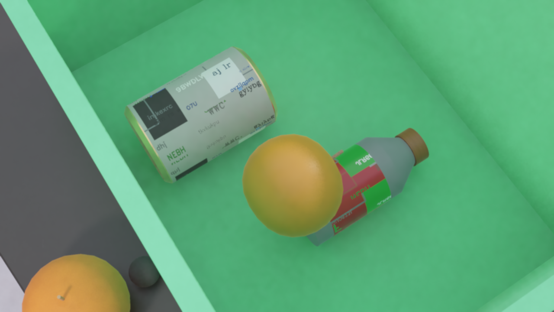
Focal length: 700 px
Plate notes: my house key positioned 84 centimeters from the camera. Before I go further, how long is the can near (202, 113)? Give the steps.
Distance from the camera: about 55.1 cm
Endpoints: (143, 148), (263, 76)
Size in the image = sqrt((263 - 143)^2 + (148 - 76)^2) = 140 px
Actual size = distance from the camera * size in the image / focal length = 55.1 * 140 / 700 = 11.0 cm
